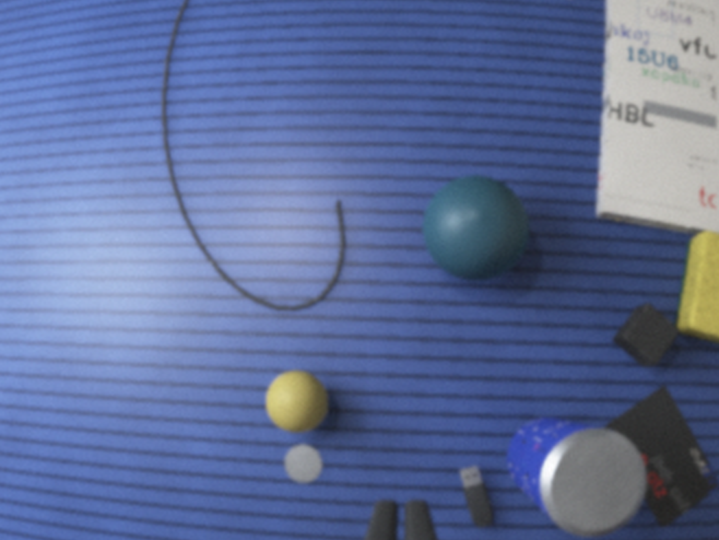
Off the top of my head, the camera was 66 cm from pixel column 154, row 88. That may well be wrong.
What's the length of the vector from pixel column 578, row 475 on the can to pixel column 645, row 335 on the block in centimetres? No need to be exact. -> Approximately 15 cm
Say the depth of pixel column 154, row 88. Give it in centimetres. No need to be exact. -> Approximately 49 cm
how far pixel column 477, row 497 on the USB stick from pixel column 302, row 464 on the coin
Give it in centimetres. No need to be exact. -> Approximately 12 cm
